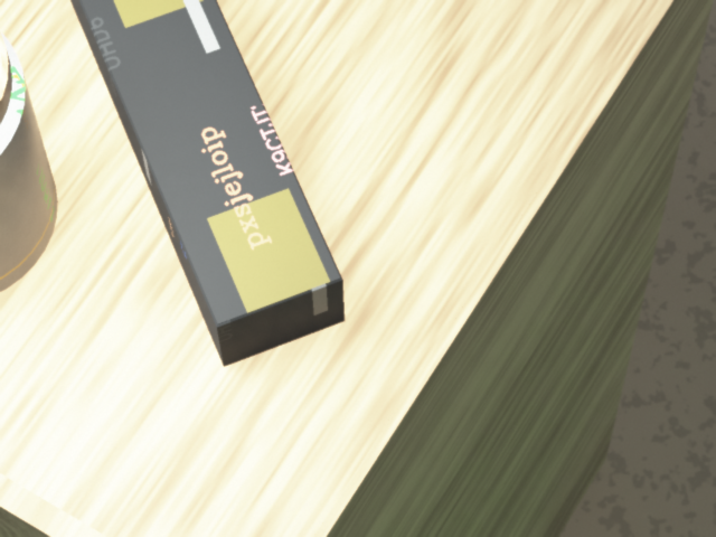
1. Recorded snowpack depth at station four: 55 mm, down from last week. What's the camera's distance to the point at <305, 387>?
About 882 mm.
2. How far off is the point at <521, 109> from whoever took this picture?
About 934 mm.
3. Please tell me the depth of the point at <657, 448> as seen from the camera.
About 1578 mm.
